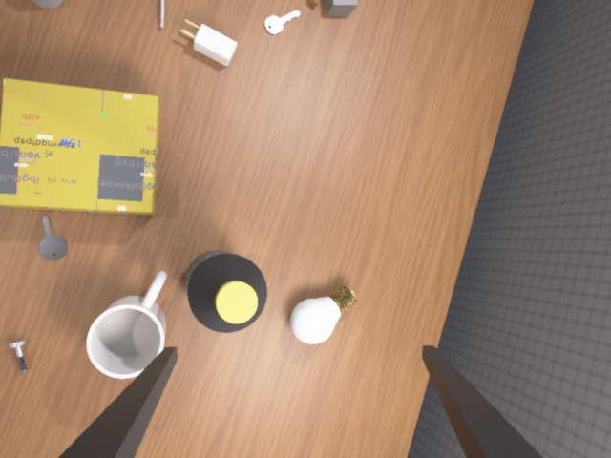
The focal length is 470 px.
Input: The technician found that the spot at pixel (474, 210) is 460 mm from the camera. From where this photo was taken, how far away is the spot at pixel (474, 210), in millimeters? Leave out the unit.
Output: 460
